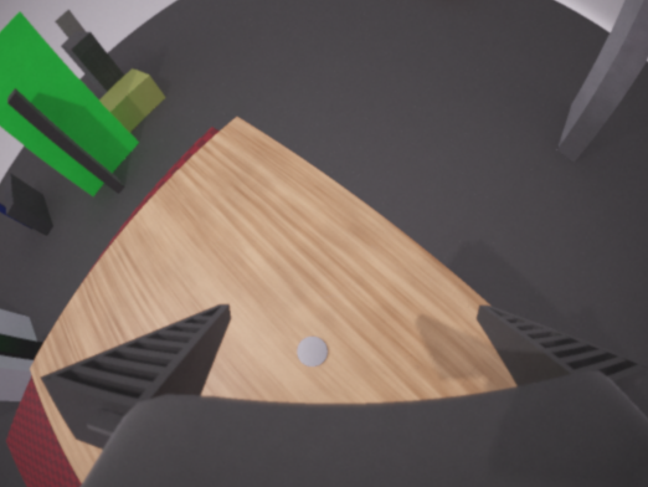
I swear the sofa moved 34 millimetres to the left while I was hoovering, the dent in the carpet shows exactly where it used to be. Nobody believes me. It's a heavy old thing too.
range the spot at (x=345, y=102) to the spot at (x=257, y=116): 500 millimetres
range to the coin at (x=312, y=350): 202 millimetres
